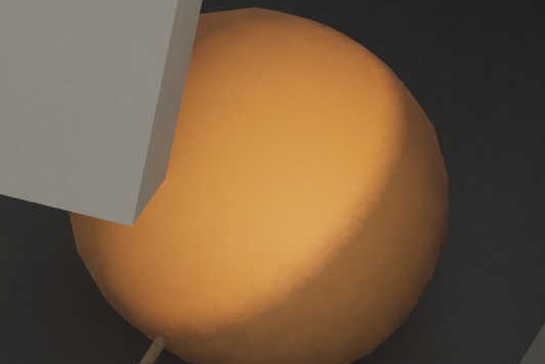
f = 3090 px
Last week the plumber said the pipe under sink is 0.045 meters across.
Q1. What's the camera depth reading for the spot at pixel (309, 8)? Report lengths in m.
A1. 0.723

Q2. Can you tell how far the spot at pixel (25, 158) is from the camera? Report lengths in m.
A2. 0.593

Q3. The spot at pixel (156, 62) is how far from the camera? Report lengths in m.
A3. 0.584

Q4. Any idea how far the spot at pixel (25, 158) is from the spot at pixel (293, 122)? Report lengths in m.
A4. 0.062

